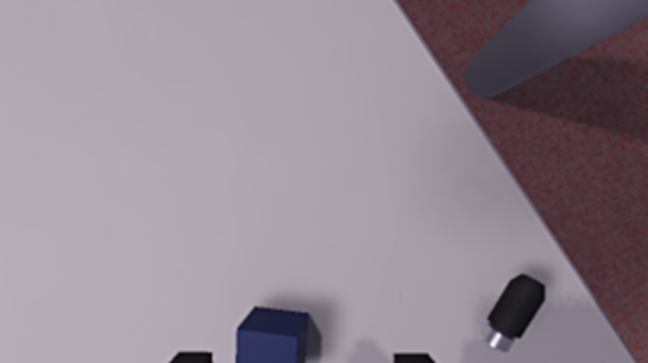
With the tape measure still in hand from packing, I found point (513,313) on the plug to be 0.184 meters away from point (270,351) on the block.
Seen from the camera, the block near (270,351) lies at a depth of 0.3 meters.
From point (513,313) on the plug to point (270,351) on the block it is 0.184 meters.
